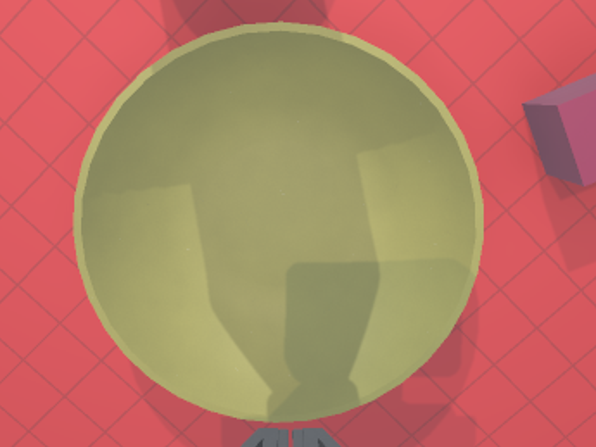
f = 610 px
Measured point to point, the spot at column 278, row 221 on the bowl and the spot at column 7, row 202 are 0.12 m apart.
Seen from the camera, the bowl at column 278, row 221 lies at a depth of 0.266 m.
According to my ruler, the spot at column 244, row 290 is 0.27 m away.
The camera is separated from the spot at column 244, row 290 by 0.27 m.
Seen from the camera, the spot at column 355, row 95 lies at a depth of 0.239 m.
